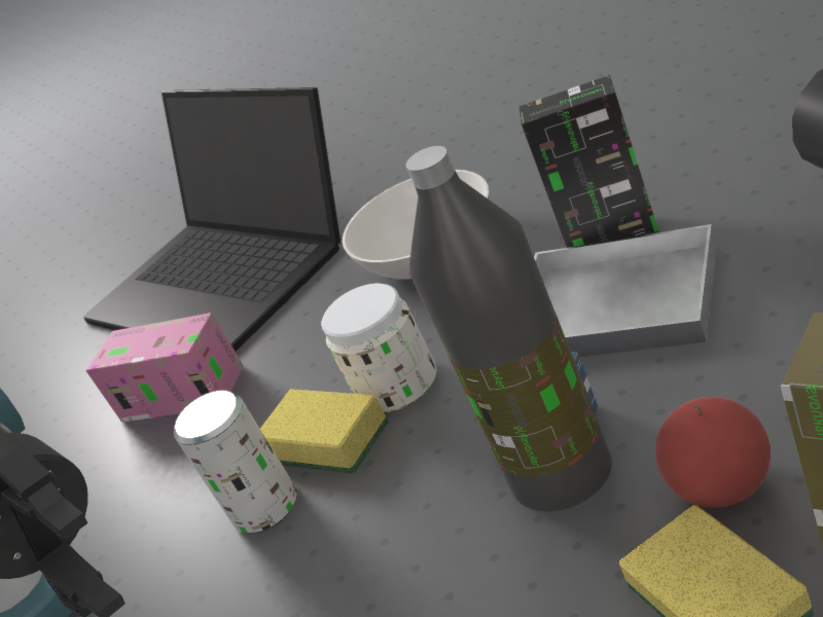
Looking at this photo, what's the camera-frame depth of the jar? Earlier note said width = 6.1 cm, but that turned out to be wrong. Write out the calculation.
Physical size ≈ 8.2 cm
Edges: (339, 367), (418, 328)
Size in the image = √((418 - 339)² + (367 - 328)²) = 88 px
Focal length ≈ 1140 px
Depth = focal length × physical size / size in the image = 1140 × 8.2 / 88 = 106.2 cm
